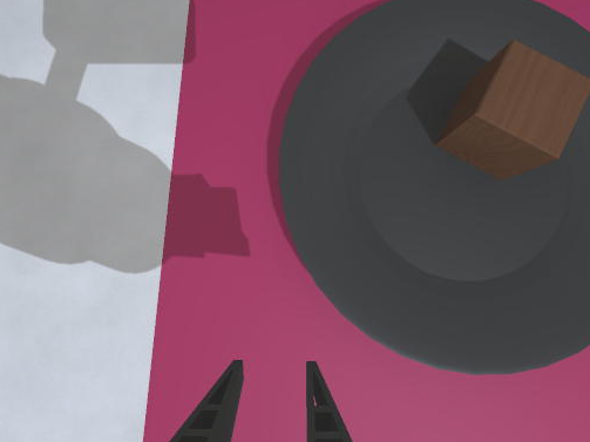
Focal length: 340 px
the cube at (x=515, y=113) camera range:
5.9in
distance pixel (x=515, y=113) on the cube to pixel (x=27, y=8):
10.8in
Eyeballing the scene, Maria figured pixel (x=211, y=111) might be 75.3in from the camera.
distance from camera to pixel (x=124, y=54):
7.8in
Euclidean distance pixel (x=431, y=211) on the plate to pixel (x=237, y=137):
4.6in
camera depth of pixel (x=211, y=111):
7.7in
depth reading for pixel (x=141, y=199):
7.4in
